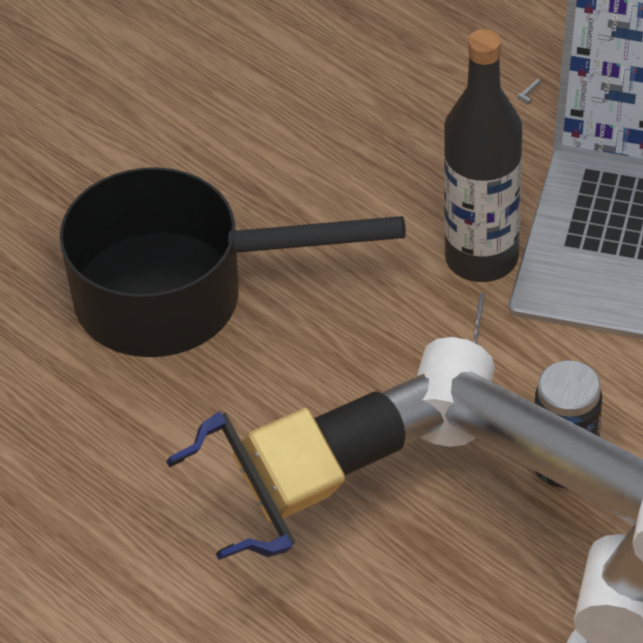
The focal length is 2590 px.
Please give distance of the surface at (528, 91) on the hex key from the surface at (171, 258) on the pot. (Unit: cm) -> ~44 cm
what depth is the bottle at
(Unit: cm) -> ~251 cm
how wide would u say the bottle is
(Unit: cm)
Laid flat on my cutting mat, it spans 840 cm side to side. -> Roughly 7 cm. The 840 cm figure must have the wrong number or unit.
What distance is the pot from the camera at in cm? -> ~263 cm
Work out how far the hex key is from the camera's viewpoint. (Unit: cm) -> ~280 cm
